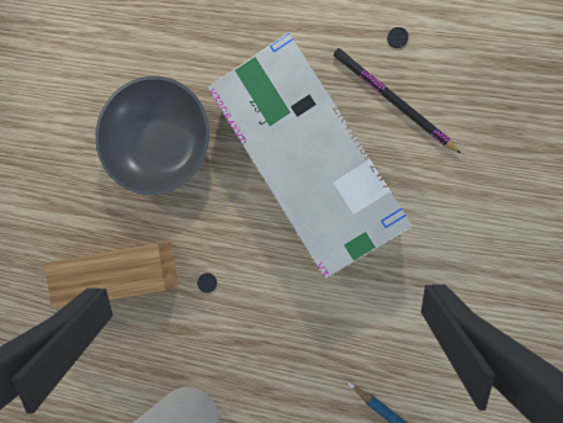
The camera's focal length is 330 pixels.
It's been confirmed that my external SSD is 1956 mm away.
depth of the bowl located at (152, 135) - 314 mm
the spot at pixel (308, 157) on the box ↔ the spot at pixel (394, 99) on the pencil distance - 99 mm
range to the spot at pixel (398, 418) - 275 mm
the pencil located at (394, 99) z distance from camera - 284 mm
